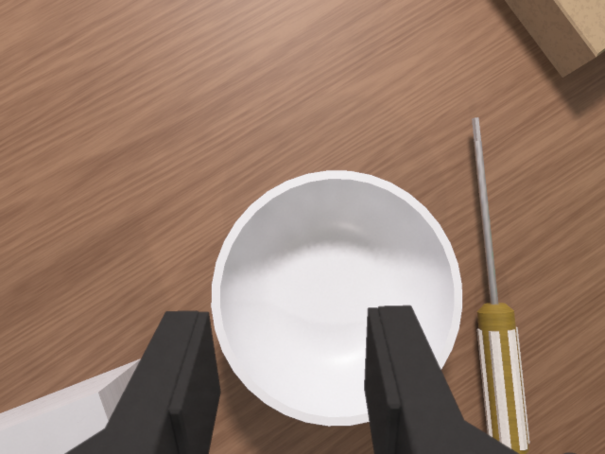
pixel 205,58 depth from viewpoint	19.7 centimeters
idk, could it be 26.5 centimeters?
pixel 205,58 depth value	19.7 centimeters
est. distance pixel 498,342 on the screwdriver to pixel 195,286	12.4 centimeters
